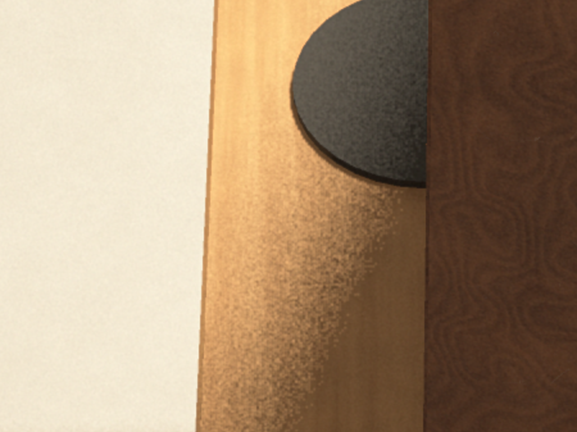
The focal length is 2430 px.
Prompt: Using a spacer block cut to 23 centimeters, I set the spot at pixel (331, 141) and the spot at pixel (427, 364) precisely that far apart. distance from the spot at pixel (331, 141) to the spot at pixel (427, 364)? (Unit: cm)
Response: 23 centimeters

